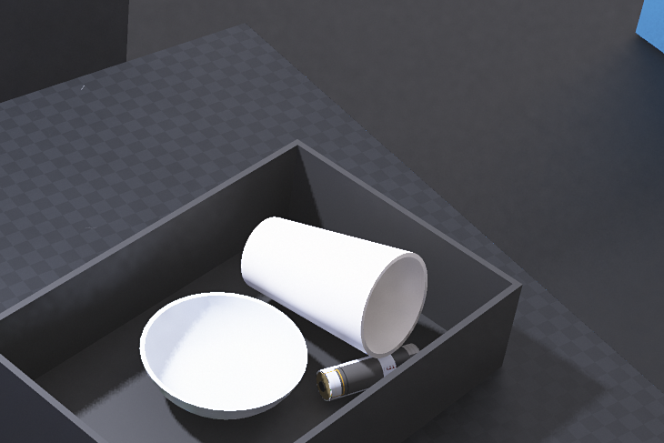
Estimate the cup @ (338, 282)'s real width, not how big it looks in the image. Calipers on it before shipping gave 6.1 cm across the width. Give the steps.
Actual size = 6.1 cm (as stated)
No estimate is needed, so the answer is 6.1 cm.
